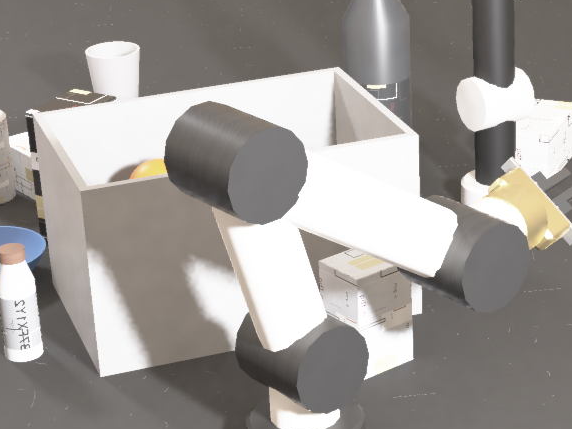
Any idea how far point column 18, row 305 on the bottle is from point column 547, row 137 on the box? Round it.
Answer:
0.8 m.
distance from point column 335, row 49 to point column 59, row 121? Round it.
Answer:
1 m.
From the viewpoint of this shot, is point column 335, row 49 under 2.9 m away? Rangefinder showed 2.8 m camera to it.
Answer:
Yes.
